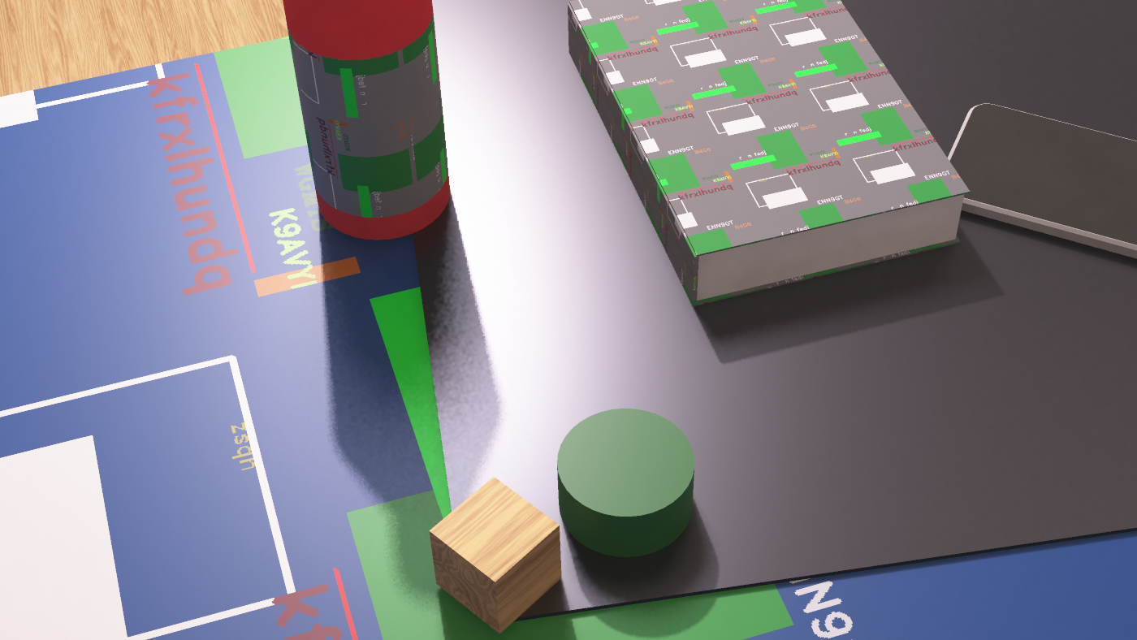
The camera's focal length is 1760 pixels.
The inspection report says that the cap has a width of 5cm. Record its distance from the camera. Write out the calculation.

Physical size: about 5.0 cm (from the question)
Opposite edges: (558, 482), (693, 482)
Size in the image = 693 - 558 = 135 px
Distance from the camera = focal length * physical size / size in the image = 1760 * 5.0 / 135 = 65.2 cm
